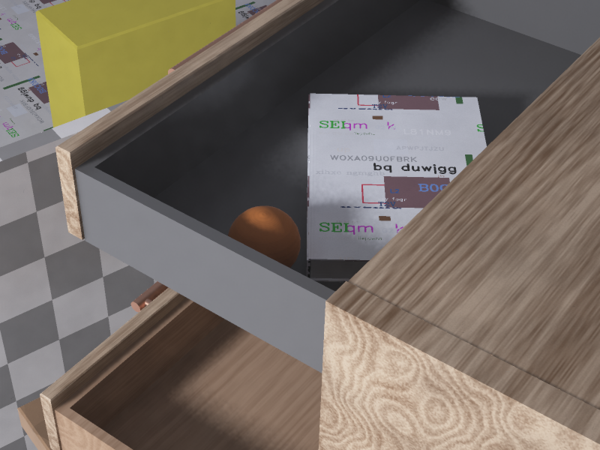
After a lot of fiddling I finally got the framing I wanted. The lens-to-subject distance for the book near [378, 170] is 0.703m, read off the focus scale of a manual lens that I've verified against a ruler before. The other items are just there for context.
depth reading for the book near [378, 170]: 0.703m
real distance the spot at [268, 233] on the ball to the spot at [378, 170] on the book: 0.112m
